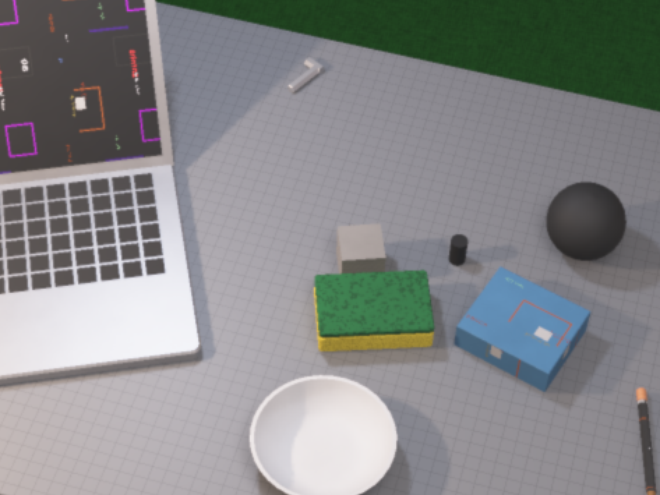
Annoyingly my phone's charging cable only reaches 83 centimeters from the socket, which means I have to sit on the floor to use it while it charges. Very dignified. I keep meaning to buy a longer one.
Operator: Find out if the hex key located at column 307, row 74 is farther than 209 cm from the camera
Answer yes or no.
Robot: No.
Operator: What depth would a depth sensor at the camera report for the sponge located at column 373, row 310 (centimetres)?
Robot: 130 cm.
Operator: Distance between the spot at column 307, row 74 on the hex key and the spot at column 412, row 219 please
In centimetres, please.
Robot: 19 cm.
